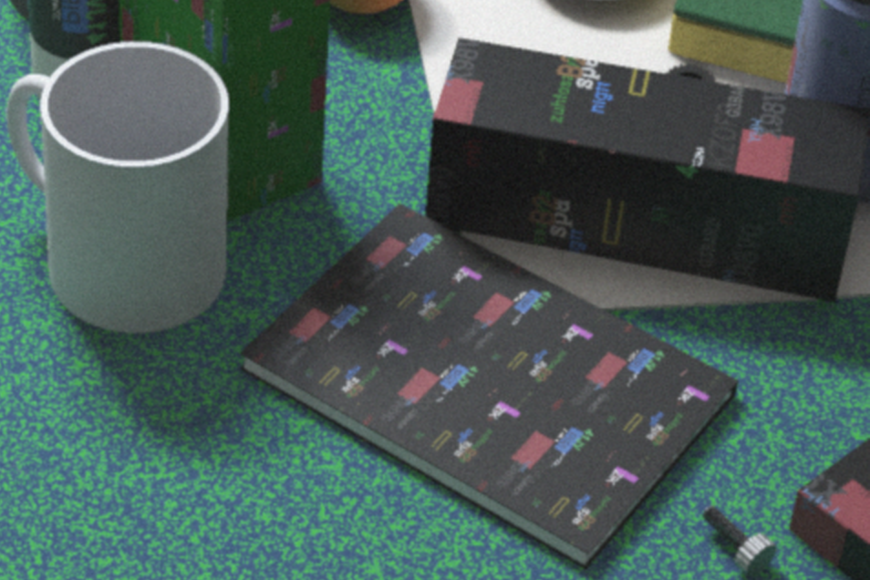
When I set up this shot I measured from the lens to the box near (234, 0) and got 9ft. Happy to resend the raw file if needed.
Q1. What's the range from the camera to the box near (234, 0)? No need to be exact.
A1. 9ft

